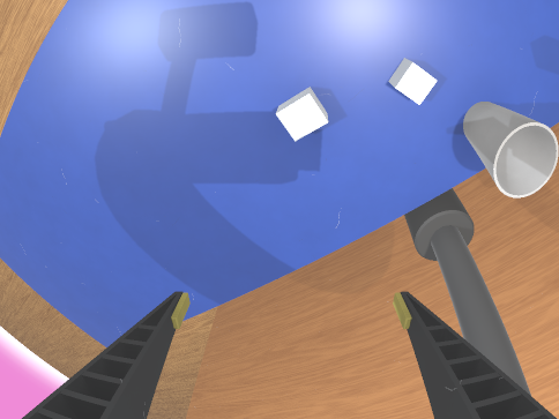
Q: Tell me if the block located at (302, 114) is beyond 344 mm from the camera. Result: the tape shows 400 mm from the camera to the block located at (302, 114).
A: Yes.
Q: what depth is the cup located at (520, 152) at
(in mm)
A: It's 360 mm away.
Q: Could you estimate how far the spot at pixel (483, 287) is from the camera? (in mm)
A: The camera is 366 mm from the spot at pixel (483, 287).
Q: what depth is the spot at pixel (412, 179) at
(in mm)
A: Depth: 480 mm.
